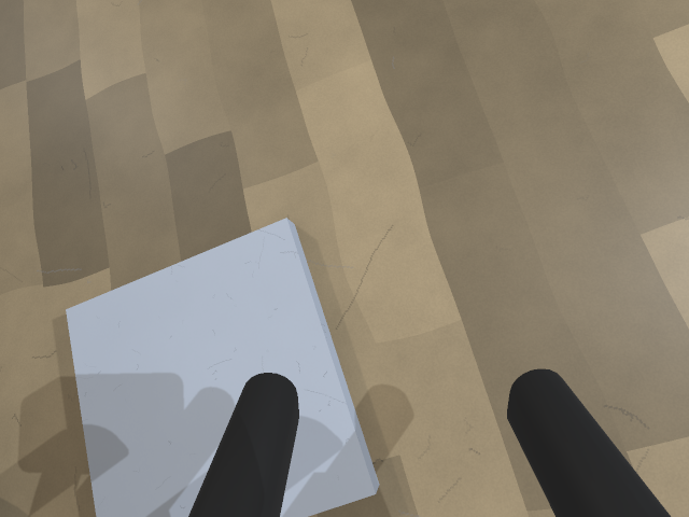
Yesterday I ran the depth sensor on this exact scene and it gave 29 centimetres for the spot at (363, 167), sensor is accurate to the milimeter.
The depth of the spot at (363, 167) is 29 centimetres.
